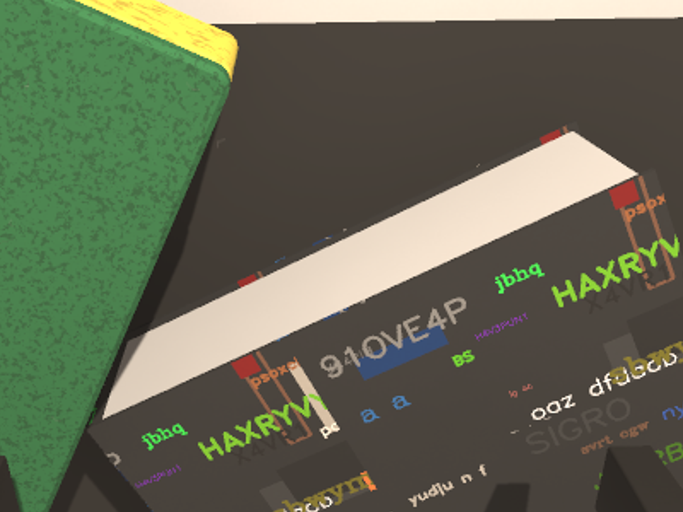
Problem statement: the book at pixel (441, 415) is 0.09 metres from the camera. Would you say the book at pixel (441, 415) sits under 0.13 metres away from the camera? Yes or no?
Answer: yes
